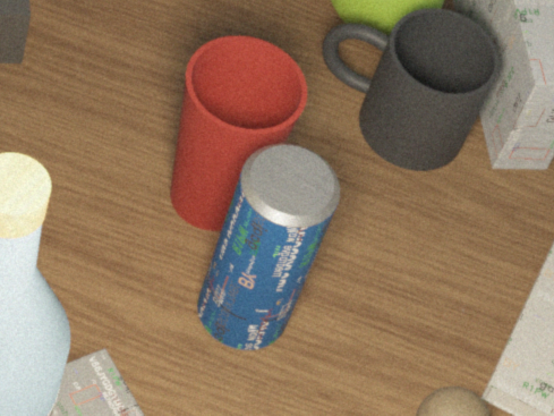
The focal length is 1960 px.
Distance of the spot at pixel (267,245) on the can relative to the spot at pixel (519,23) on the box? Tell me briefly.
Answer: Close to 258 mm.
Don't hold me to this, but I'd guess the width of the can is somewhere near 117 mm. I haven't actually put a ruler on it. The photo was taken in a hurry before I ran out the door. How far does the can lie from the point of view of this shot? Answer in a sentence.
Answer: Its depth is about 1026 mm.
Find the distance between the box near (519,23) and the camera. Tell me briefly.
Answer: Estimated at 1193 mm.
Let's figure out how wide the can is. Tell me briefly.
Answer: Probably around 51 mm.
